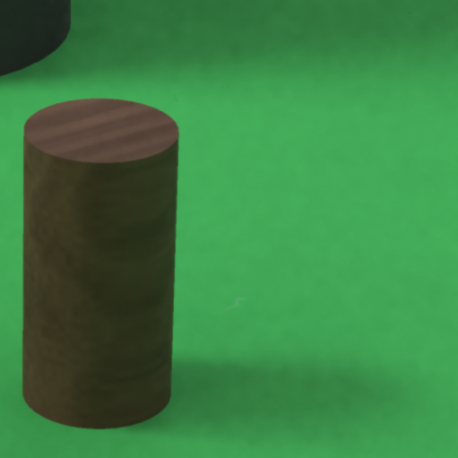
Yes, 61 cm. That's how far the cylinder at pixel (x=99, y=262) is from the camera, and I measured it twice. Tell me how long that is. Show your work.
Distance from the camera = 61.0 cm (given)
Edges: (99, 428), (101, 99)
Apparent size = √((101 − 99)² + (428 − 99)²) = 329 px
Focal length ≈ 3030 px
Physical size = distance from the camera × apparent size ÷ focal length = 61.0 × 329 ÷ 3030 = 6.6 cm
